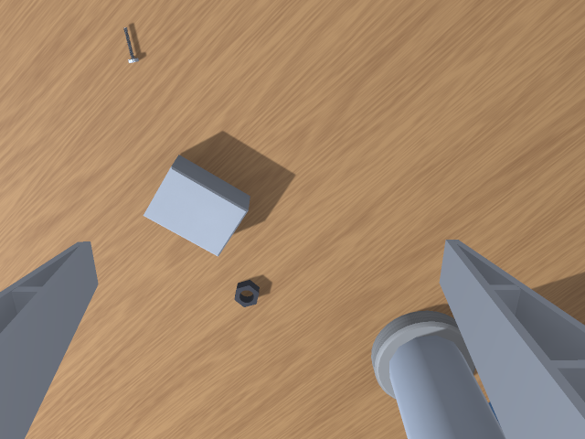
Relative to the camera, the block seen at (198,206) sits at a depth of 39 cm.
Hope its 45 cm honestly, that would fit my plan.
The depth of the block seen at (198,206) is 39 cm.
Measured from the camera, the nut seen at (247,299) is 45 cm away.
